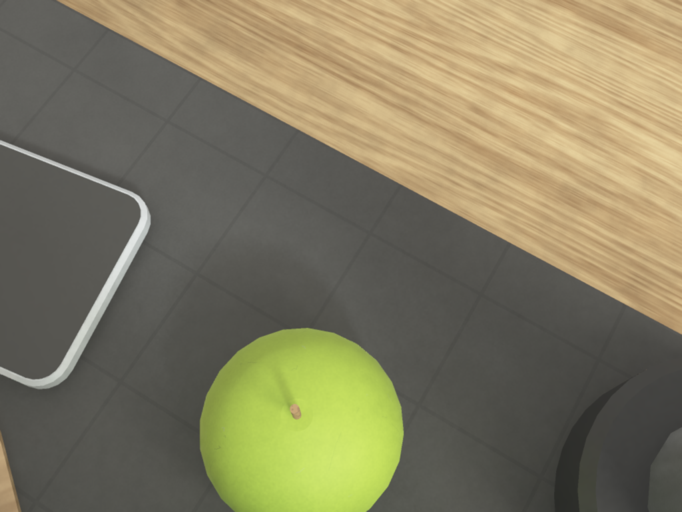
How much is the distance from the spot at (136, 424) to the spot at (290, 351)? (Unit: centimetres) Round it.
8 centimetres
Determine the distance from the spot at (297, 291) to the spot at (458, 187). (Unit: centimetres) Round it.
78 centimetres
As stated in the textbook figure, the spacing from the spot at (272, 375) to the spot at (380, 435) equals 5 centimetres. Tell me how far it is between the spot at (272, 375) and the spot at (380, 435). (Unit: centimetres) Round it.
5 centimetres
